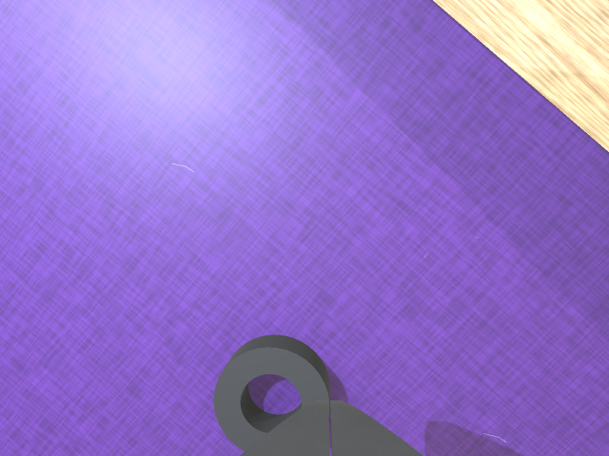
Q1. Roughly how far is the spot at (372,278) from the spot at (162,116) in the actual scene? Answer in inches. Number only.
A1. 6

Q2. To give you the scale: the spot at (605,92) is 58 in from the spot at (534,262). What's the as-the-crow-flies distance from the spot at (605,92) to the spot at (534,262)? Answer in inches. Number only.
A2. 58

